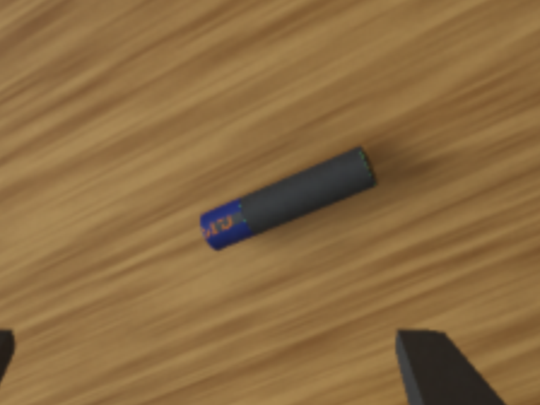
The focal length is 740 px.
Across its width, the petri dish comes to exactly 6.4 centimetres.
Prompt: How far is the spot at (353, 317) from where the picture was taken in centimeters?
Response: ~20 centimetres

